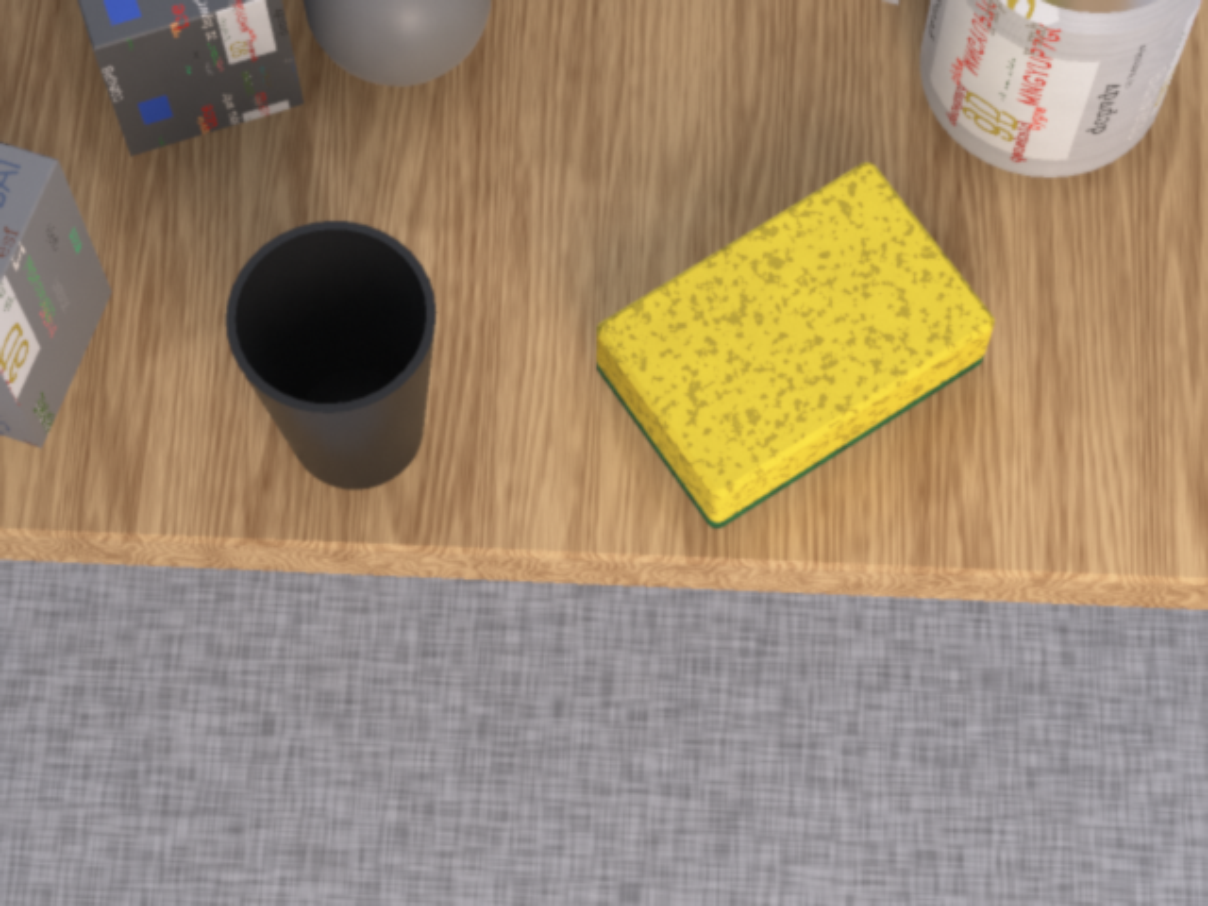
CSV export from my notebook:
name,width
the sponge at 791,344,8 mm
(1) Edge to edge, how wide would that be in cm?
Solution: It looks closer to 8 centimeters, so I'd double-check that 8 mm.
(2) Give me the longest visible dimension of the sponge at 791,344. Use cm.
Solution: roughly 12 centimeters
